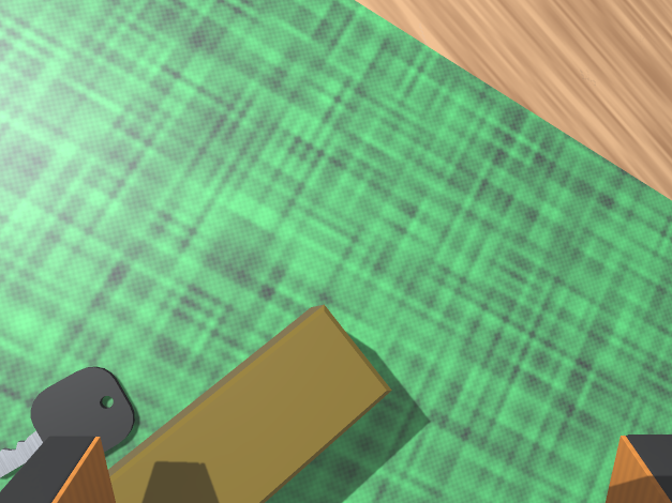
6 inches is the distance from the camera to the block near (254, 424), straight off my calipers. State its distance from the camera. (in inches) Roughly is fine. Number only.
6
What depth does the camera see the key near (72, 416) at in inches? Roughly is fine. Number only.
7
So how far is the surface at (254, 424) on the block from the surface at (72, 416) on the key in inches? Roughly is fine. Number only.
3
